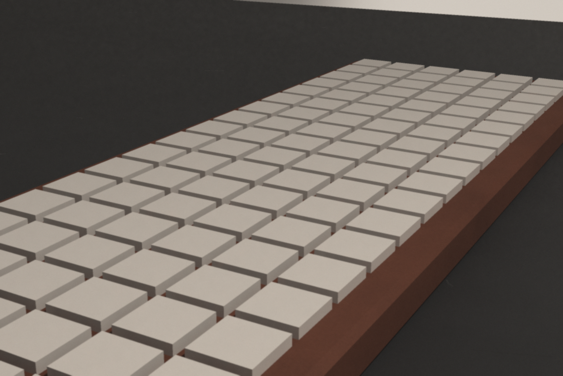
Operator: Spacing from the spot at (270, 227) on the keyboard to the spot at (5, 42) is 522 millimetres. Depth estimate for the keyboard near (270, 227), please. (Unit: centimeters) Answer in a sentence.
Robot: The camera sees the keyboard near (270, 227) at a depth of 27.7 cm.
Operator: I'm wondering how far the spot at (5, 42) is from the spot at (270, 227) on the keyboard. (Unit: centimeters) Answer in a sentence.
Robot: A straight line from the spot at (270, 227) on the keyboard to the spot at (5, 42) would be 52.2 cm long.
